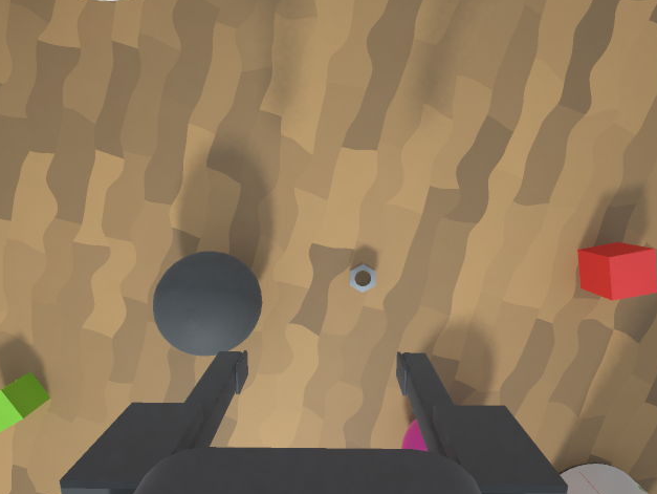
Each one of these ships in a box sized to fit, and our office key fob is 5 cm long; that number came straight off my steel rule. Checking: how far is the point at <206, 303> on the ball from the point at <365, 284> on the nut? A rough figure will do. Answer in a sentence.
Measured in 3D, the distance from the point at <206, 303> on the ball to the point at <365, 284> on the nut is 10 cm.
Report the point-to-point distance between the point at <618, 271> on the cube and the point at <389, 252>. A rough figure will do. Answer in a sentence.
The point at <618, 271> on the cube and the point at <389, 252> are 13 cm apart.
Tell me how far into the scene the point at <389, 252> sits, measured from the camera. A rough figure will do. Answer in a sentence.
In camera coordinates, the point at <389, 252> has a depth of 23 cm.
